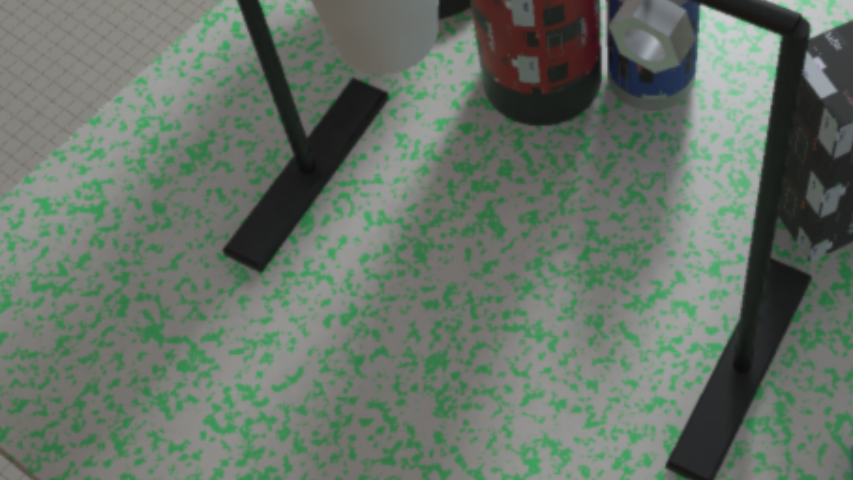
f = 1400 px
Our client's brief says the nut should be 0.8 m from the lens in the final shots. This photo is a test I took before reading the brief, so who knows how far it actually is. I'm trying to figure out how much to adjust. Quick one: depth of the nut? 0.624 m
